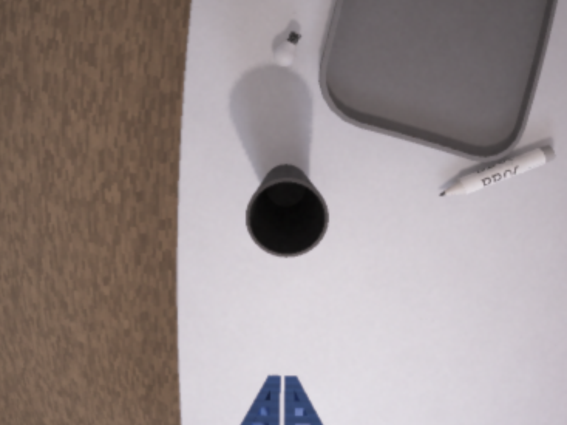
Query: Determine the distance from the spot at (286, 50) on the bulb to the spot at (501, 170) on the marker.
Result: 25 cm
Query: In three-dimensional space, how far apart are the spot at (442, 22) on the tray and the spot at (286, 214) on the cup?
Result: 25 cm
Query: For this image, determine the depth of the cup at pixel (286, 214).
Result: 44.7 cm
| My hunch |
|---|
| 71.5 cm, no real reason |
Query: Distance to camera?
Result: 44.7 cm
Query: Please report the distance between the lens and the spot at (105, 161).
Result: 132.3 cm
